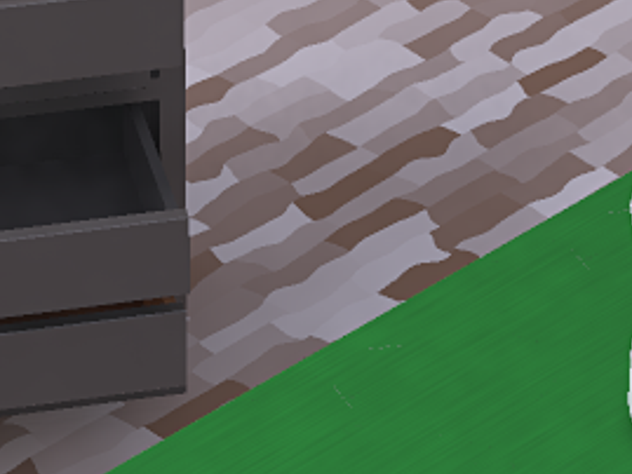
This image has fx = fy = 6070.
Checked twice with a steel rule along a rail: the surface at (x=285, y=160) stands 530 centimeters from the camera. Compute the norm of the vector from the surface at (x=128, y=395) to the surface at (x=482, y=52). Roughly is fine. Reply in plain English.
The distance from the surface at (x=128, y=395) to the surface at (x=482, y=52) is 61 centimeters.
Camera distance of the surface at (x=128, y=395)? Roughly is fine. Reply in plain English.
The range from the camera to the surface at (x=128, y=395) is 501 centimeters.
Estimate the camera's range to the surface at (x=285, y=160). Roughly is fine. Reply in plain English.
In camera coordinates, the surface at (x=285, y=160) has a depth of 530 centimeters.
